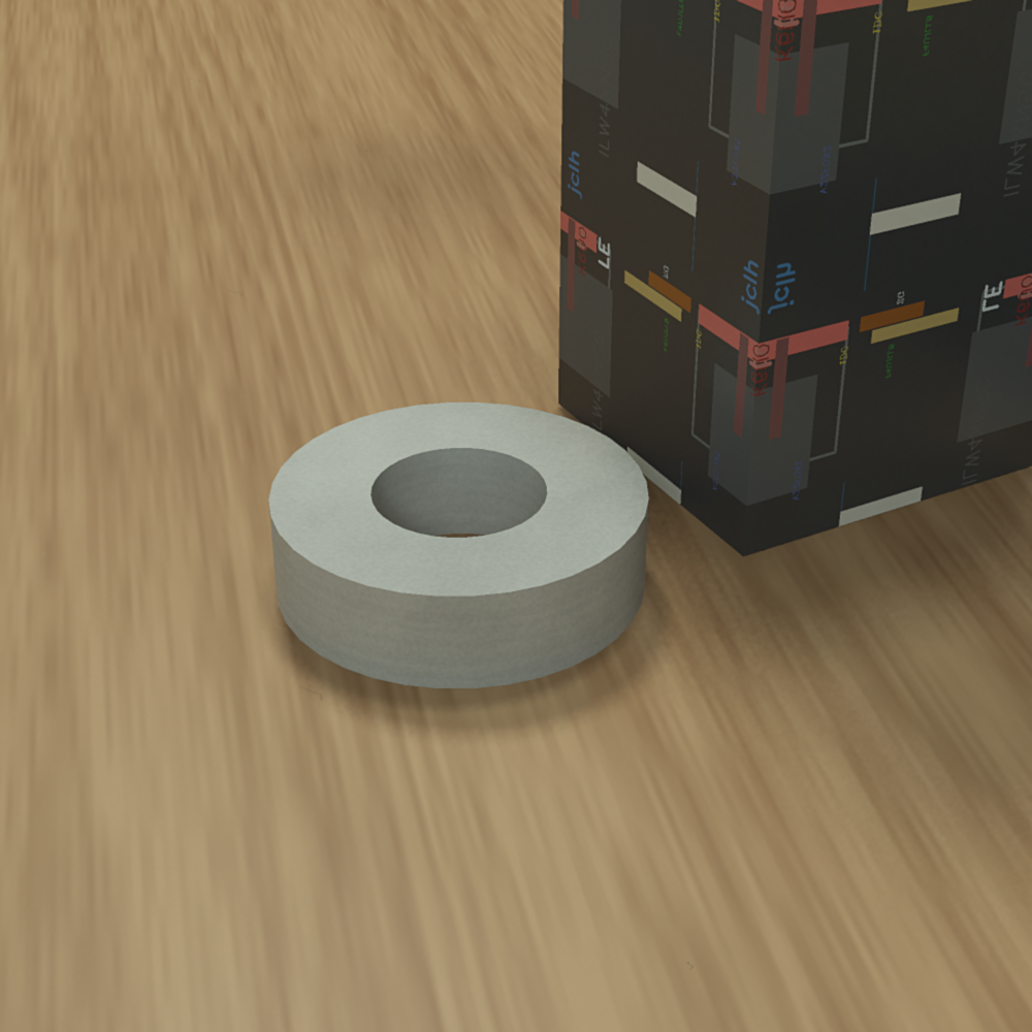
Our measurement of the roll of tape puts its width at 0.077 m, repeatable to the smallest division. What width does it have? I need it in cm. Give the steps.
Physical size ≈ 7.7 cm (as stated)
So the width is 7.7 cm.
